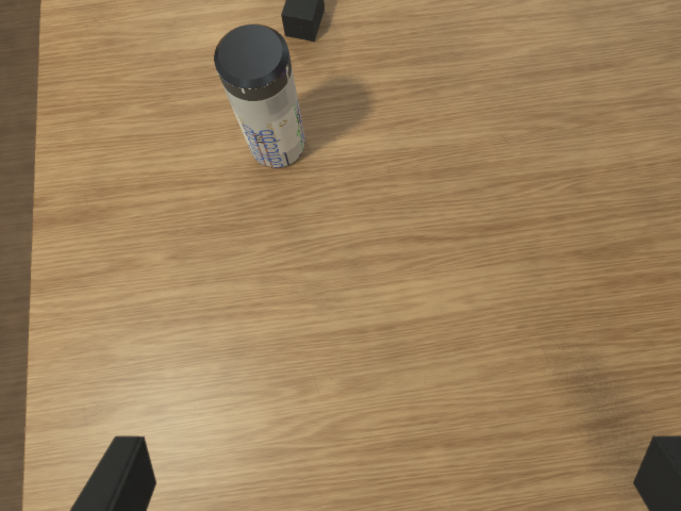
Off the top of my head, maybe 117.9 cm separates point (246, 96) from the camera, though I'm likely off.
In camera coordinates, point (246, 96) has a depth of 35.5 cm.
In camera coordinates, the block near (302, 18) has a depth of 47.9 cm.
